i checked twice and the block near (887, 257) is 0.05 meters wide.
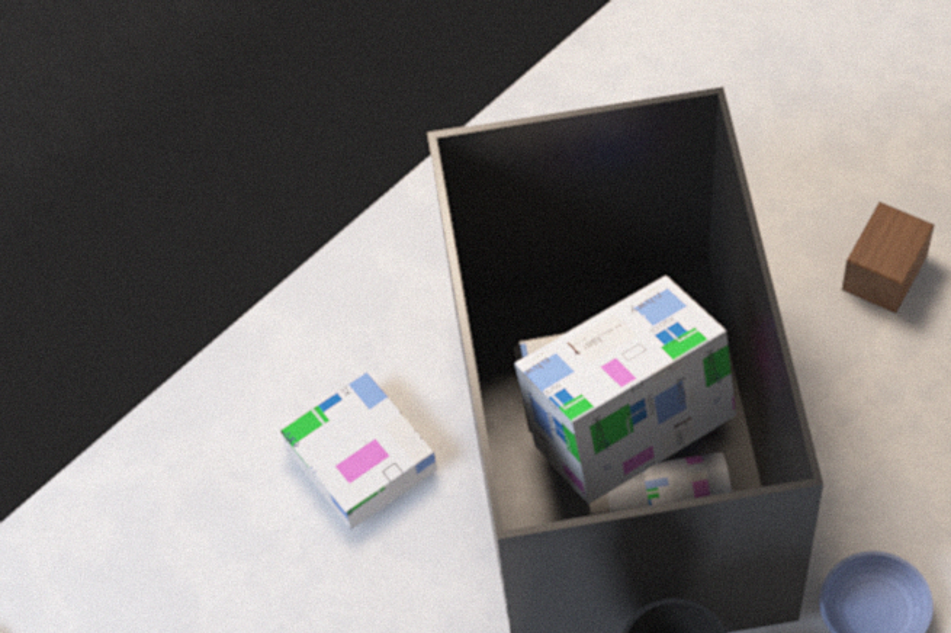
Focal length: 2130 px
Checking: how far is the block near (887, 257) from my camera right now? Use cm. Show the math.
Physical size = 5.0 cm (as stated)
Edge pixels: (857, 241), (918, 272)
Size in pixels = √((918 − 857)² + (272 − 241)²) = 68 px
Distance = focal length × physical size ÷ size in pixels = 2130 × 5.0 ÷ 68 = 156.6 cm
